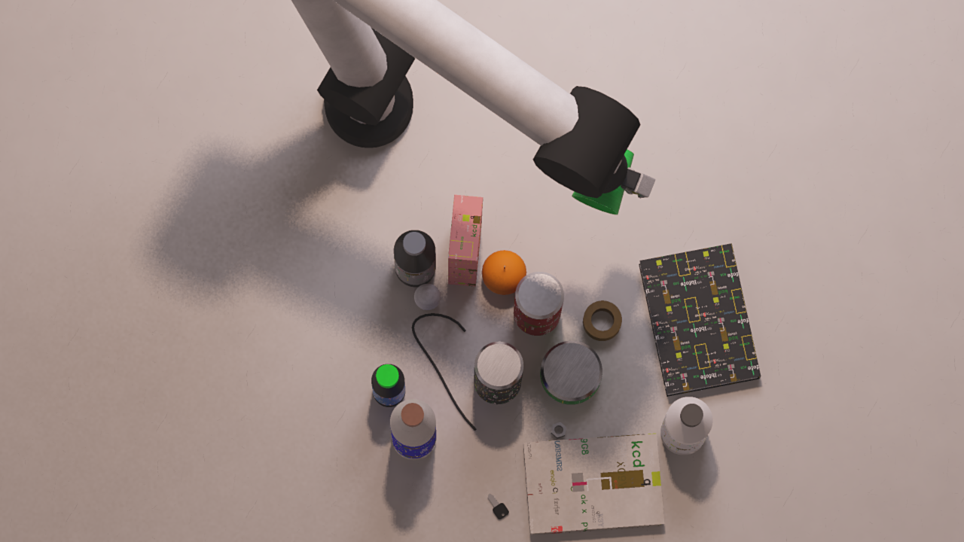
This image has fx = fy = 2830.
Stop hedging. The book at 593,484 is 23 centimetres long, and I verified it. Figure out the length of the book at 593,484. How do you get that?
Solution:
Real span ~ 23.0 cm (your figure)
No estimate is needed, so the answer is 23.0 cm.
